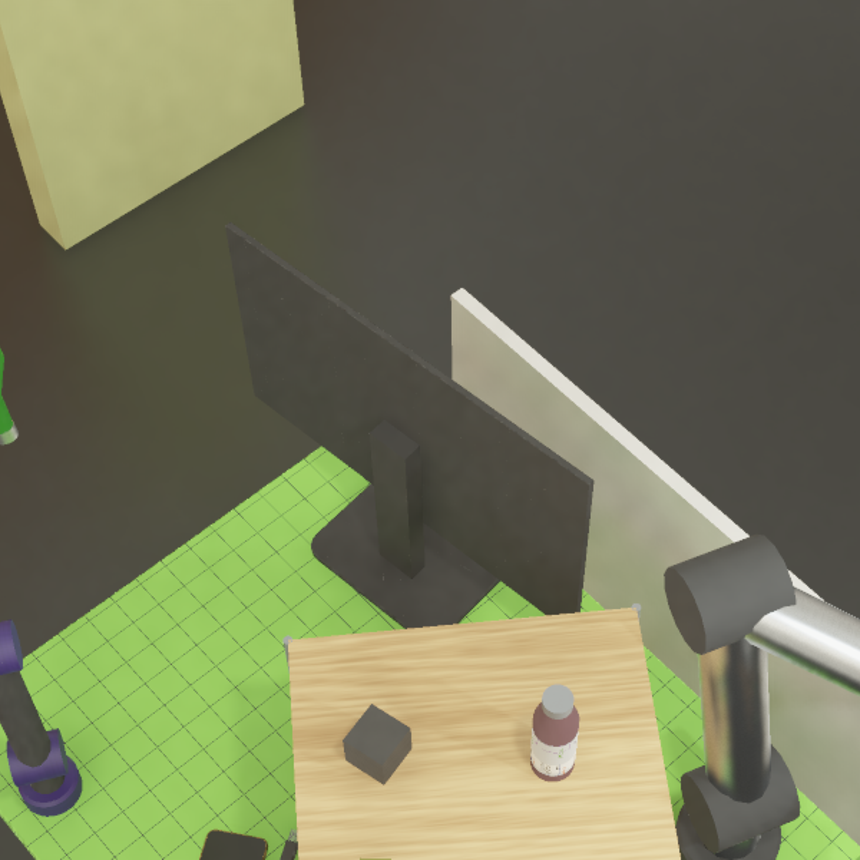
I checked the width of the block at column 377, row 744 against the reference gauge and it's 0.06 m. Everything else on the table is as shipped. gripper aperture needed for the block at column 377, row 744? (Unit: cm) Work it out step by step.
Real size = 6.0 cm (given)
So the width is 6.0 cm.
